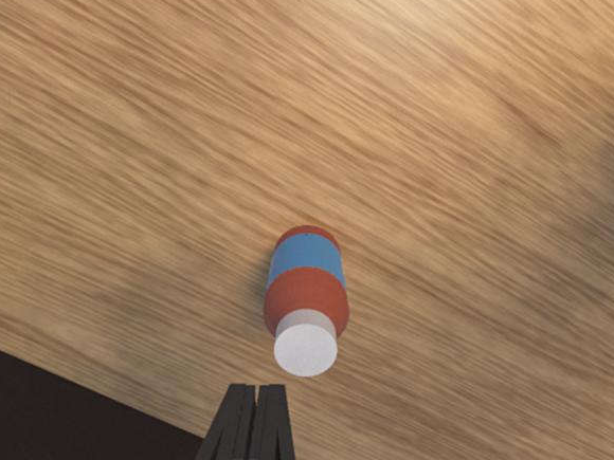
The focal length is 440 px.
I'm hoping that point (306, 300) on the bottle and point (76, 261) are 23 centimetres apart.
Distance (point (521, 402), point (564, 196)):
17.4 centimetres
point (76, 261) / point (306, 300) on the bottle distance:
18.5 centimetres
